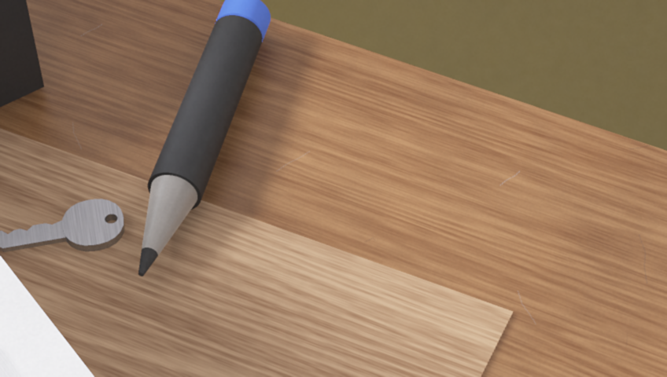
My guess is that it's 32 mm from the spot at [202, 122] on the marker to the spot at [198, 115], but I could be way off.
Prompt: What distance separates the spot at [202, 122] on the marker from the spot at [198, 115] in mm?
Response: Approximately 3 mm

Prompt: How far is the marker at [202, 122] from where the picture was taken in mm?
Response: Approximately 475 mm

